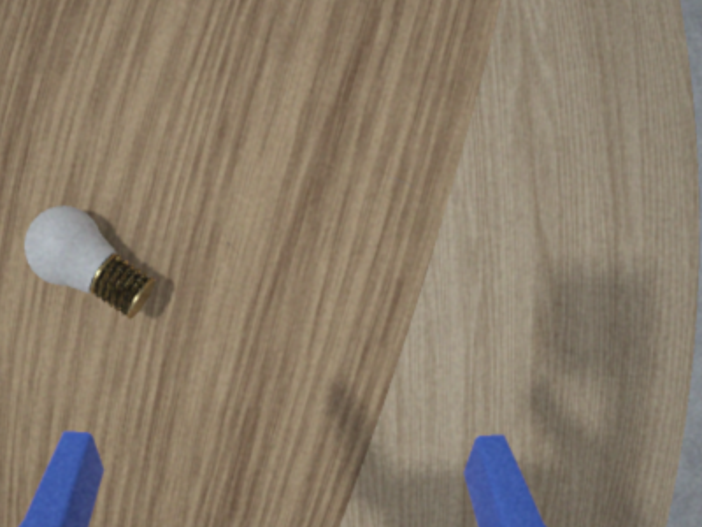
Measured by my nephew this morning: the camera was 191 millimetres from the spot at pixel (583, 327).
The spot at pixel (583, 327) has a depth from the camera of 191 millimetres.
